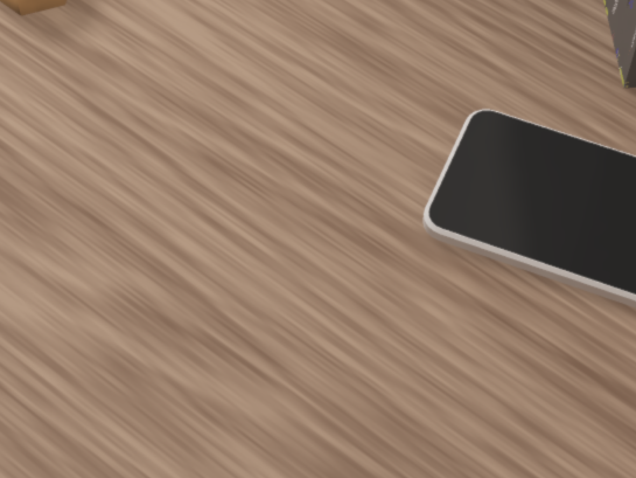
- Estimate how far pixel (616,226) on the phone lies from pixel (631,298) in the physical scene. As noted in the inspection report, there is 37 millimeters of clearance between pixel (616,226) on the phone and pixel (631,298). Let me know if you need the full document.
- 37 millimeters.
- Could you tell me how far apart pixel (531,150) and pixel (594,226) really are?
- 49 millimeters.
